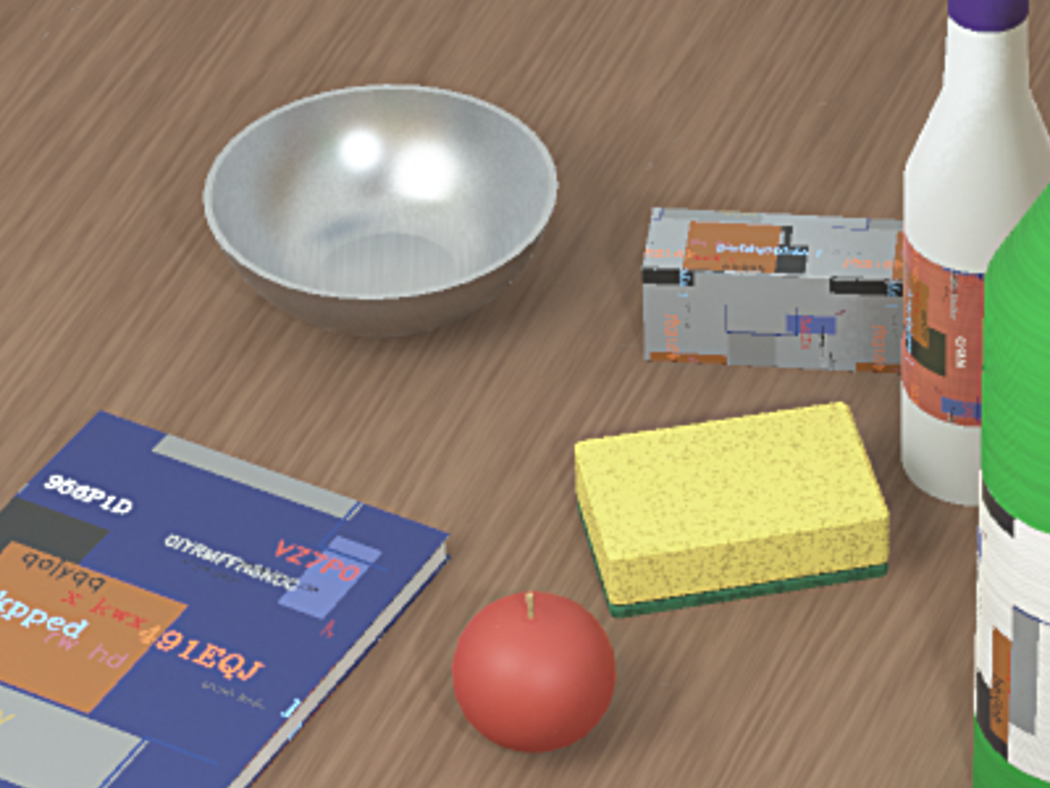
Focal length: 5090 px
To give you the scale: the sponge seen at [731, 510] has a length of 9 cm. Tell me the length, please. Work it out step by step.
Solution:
Real size = 9.0 cm (from the question)
There's nothing to calculate: the length is 9.0 cm.
